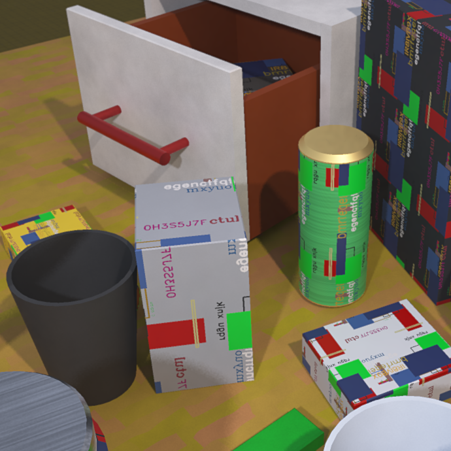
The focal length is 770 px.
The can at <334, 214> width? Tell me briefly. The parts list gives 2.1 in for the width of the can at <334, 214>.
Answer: 2.1 in wide.
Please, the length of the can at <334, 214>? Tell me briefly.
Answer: It's 5.7 in long.
